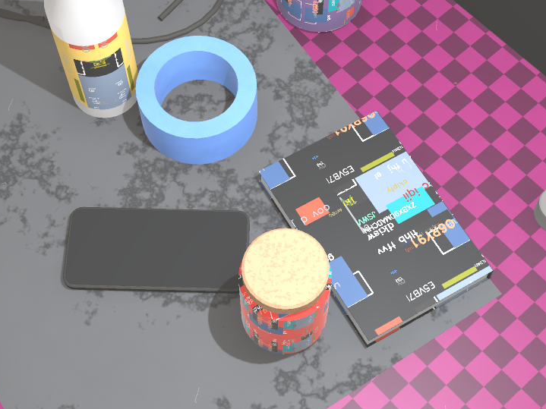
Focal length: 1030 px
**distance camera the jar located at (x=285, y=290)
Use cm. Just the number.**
78.1

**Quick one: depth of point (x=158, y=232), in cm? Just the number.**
91.2

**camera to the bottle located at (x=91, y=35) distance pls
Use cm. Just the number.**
85.7

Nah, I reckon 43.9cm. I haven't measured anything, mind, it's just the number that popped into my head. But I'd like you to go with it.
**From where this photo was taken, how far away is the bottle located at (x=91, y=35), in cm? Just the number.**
85.7

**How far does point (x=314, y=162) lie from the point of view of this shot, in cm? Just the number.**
93.1

